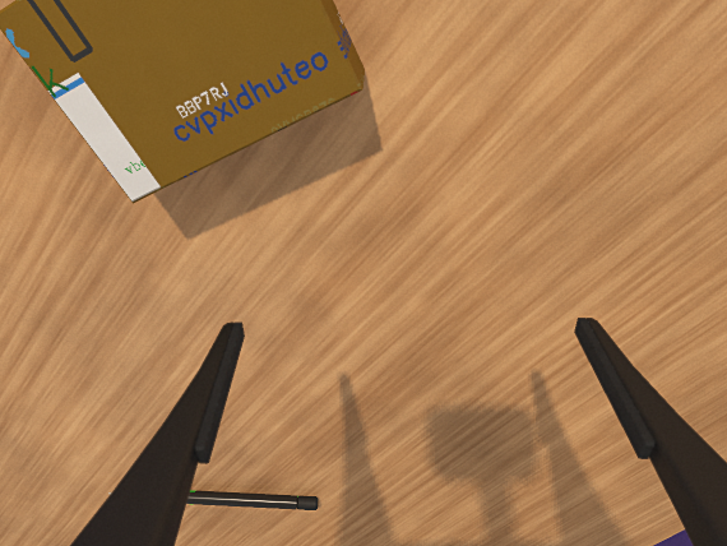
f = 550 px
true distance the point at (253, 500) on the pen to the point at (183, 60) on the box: 24 centimeters
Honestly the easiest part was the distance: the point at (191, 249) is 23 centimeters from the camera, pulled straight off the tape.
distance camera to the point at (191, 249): 23 centimeters
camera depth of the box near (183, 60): 16 centimeters
